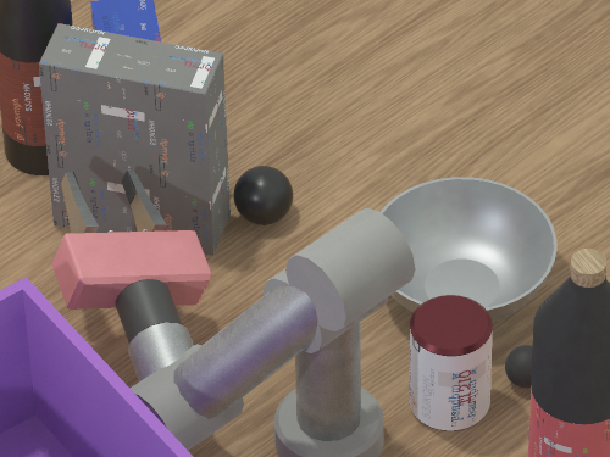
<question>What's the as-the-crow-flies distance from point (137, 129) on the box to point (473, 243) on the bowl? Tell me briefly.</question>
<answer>Looks like 0.34 m.</answer>
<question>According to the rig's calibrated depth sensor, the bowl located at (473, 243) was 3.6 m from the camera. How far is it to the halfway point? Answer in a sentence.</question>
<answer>That comes to 1.8 m.</answer>
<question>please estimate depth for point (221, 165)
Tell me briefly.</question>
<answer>Depth: 3.57 m.</answer>
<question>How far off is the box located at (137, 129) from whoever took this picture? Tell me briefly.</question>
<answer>Depth: 3.51 m.</answer>
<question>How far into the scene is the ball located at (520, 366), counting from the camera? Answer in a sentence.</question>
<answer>The camera is 3.46 m from the ball located at (520, 366).</answer>
